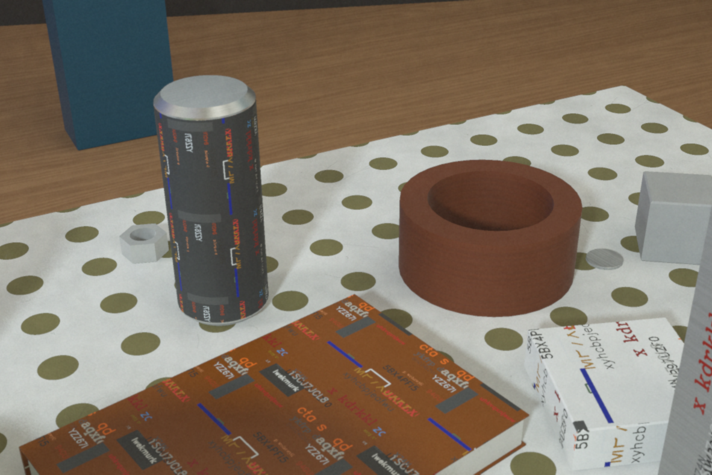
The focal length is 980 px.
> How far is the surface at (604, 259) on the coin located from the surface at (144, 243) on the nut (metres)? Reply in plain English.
About 0.289 m, straight-line.
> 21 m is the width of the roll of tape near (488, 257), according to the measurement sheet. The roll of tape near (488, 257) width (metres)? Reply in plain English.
That 21 m doesn't fit this picture. I'd estimate 0.105 m.
